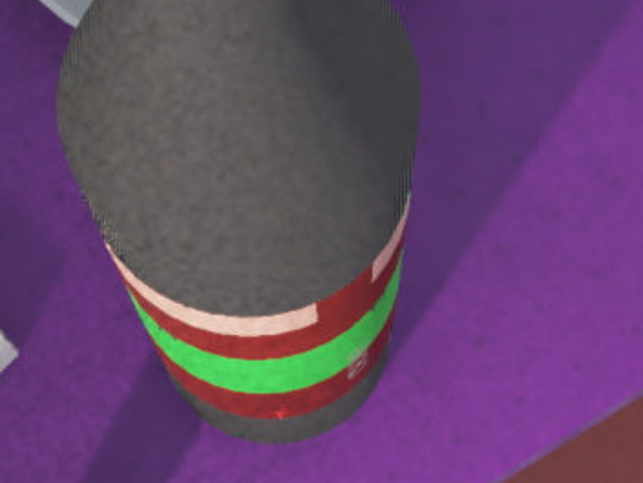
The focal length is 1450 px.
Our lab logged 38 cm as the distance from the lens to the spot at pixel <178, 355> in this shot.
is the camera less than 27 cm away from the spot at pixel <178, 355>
no

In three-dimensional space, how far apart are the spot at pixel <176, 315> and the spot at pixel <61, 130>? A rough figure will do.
6 cm

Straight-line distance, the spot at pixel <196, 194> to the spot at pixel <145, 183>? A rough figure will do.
1 cm

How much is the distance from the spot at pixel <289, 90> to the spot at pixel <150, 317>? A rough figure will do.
12 cm

